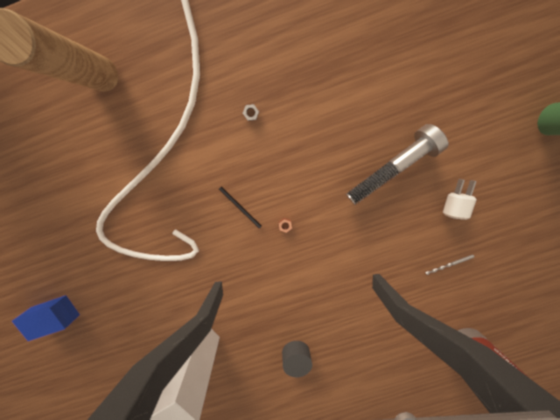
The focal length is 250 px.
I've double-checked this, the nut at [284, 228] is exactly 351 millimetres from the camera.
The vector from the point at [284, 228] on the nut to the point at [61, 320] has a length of 342 millimetres.
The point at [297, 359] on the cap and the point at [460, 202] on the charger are 330 millimetres apart.
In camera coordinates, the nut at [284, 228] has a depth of 351 millimetres.
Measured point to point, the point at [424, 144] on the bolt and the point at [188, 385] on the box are 408 millimetres apart.
